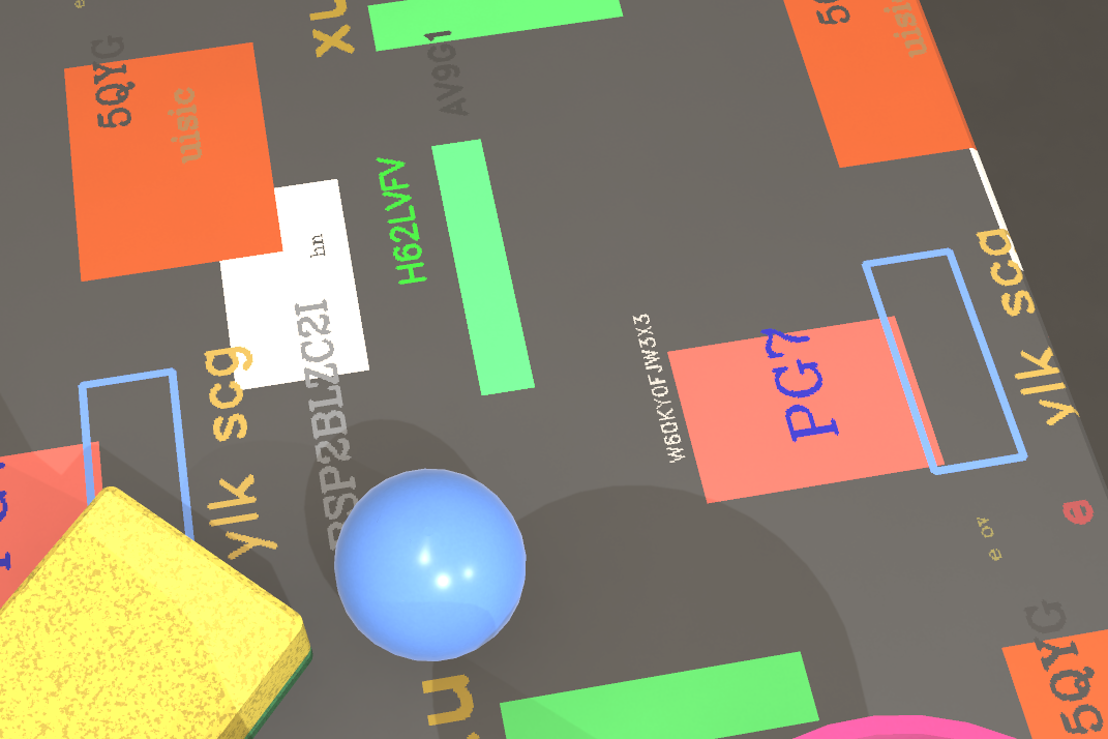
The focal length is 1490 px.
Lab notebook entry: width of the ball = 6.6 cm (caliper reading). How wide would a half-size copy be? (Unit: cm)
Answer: 3.3 cm
